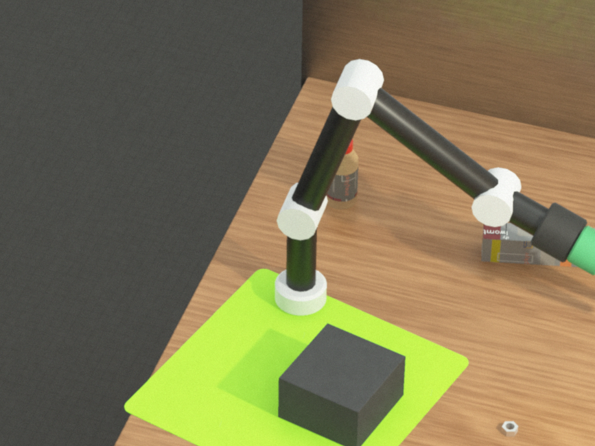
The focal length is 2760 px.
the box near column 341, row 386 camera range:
3.68 m
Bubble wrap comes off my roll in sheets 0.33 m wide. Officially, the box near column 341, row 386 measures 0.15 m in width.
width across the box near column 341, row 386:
0.15 m
